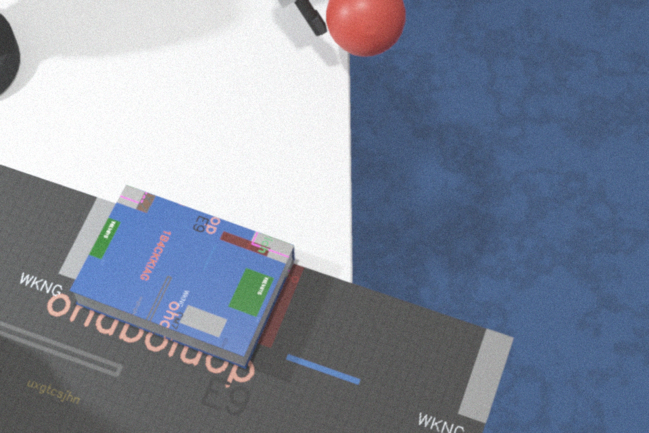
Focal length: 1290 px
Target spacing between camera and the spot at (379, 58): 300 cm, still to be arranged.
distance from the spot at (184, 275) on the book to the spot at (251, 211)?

~10.7 cm.

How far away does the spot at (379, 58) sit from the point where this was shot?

~227 cm.

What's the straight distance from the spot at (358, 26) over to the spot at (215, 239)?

~24.2 cm.

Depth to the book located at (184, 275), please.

~118.5 cm.

